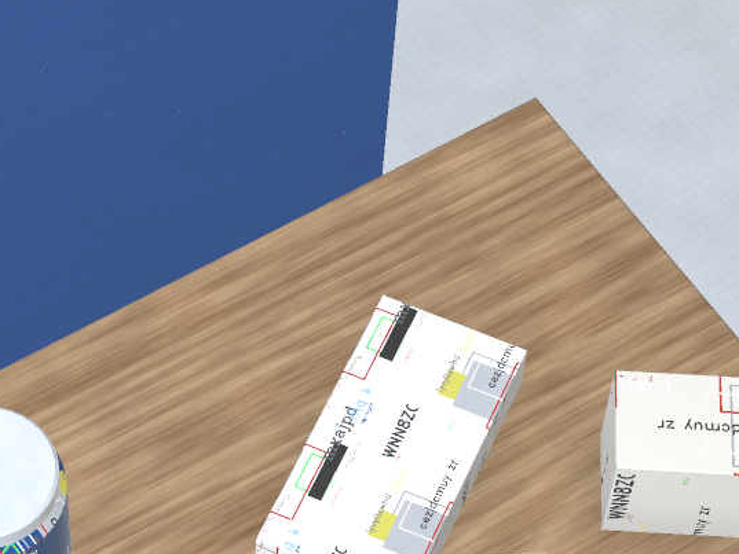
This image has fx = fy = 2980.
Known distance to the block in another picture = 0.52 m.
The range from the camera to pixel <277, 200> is 2.17 m.
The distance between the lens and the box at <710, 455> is 1.69 m.
